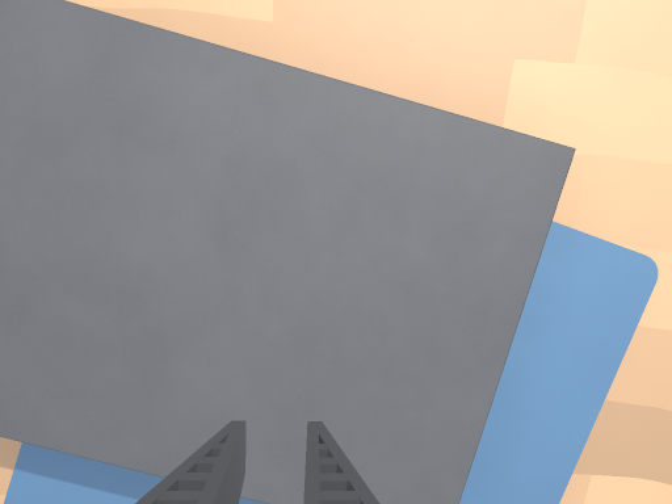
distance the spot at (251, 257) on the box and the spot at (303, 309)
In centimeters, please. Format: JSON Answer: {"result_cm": 2.9}
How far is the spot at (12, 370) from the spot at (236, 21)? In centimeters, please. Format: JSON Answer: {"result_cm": 17.1}
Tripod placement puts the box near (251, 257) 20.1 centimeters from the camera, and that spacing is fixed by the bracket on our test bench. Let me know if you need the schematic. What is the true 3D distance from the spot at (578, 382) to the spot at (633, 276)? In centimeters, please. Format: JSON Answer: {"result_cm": 5.5}
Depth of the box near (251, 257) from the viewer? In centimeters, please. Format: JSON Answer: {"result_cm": 20.1}
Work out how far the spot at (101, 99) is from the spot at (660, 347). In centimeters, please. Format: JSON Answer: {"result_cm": 26.6}
